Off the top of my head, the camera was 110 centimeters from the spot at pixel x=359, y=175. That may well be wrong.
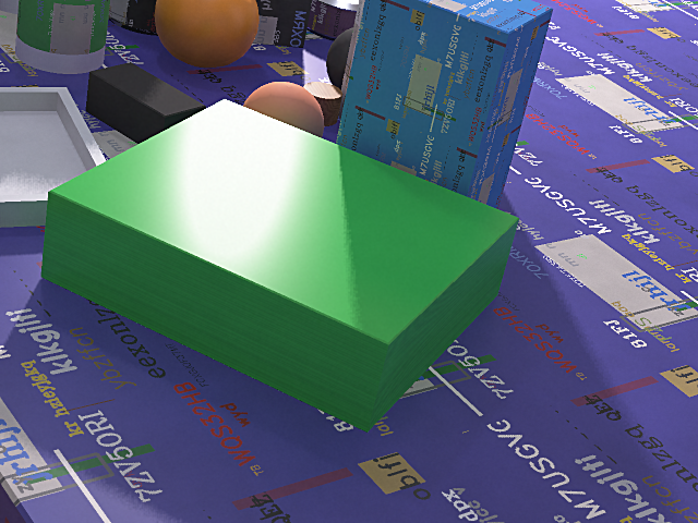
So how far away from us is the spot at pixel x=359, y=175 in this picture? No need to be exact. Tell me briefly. I'd say 82 centimeters.
